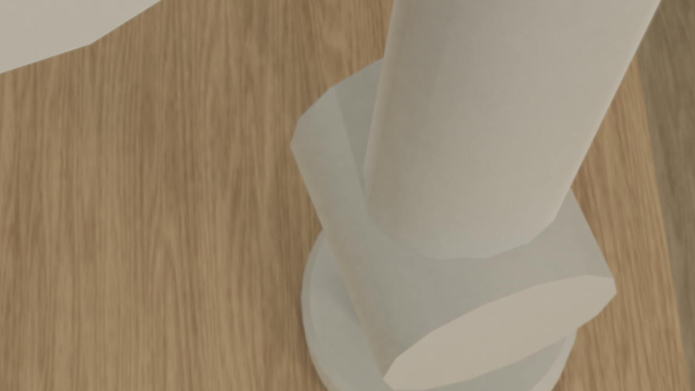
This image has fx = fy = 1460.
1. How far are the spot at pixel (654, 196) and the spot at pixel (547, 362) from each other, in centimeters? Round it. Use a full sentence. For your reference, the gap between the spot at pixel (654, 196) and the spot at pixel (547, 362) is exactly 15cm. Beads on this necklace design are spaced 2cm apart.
In the real scene, the spot at pixel (654, 196) and the spot at pixel (547, 362) are separated by 15cm, point to point.
